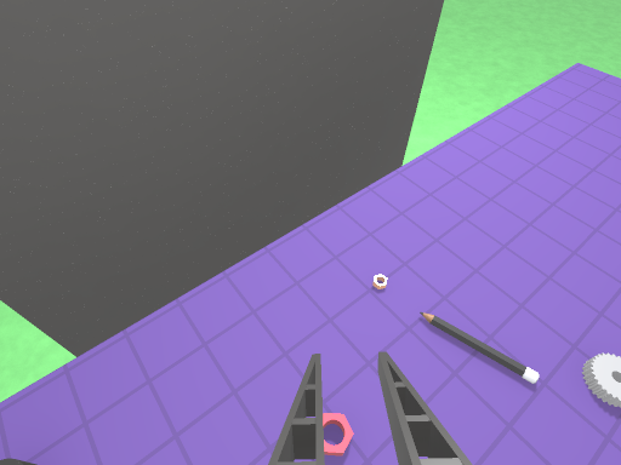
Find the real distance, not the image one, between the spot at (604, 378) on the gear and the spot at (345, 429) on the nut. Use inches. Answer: 8.5
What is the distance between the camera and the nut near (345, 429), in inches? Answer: 10.5
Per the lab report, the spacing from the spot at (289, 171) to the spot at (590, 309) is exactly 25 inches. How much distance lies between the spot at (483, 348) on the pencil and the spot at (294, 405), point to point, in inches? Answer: 10.5
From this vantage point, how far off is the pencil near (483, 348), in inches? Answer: 12.2
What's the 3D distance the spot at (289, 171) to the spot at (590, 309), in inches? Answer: 25
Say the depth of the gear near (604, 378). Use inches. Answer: 11.5
